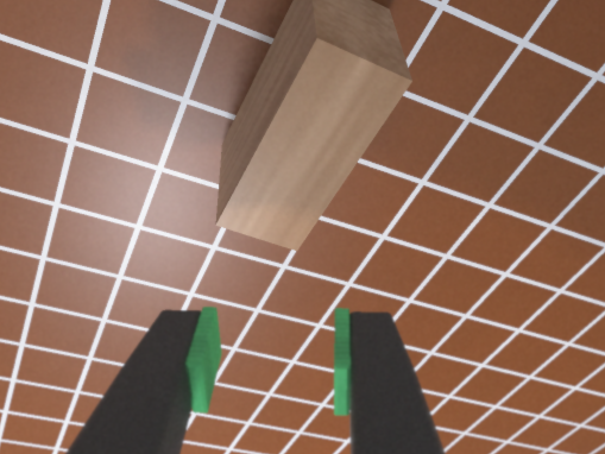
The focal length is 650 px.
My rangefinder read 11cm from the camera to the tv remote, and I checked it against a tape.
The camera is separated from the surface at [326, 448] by 31.2cm.
